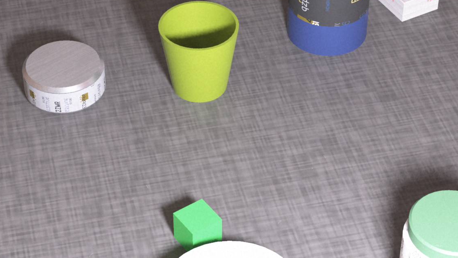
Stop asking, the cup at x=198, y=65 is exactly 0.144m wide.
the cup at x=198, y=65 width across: 0.144m.
